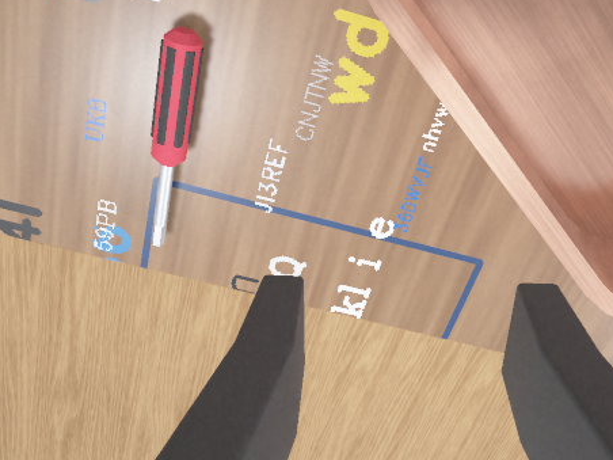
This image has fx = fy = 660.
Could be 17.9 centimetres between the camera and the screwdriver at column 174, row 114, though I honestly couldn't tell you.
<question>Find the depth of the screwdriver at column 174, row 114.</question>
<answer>It's 23.8 centimetres away.</answer>
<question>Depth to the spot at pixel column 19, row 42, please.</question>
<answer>24.3 centimetres.</answer>
